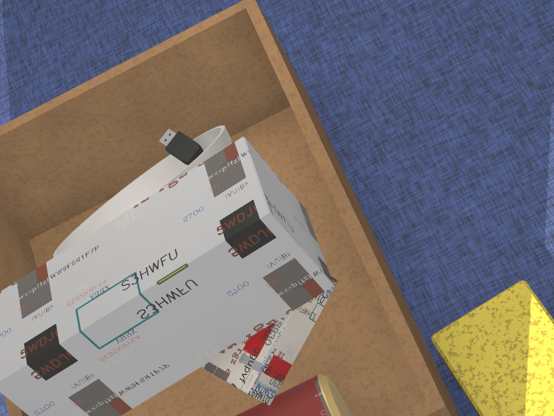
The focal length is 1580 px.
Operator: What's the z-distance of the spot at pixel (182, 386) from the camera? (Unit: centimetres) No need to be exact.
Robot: The spot at pixel (182, 386) sits about 114 cm away.
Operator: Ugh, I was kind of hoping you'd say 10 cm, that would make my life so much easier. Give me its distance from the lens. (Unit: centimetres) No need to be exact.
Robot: That's 114 cm.
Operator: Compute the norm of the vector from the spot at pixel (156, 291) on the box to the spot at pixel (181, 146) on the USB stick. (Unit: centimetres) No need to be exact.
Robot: That's roughly 22 cm.
